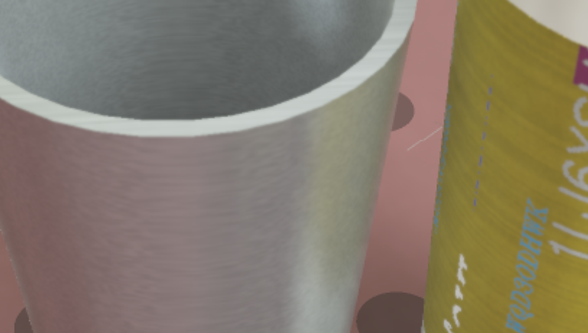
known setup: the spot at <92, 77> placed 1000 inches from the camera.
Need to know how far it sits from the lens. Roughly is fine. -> Roughly 9 inches. The 1000 inches figure must have the wrong number or unit.
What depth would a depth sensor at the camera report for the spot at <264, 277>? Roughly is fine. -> 8 inches
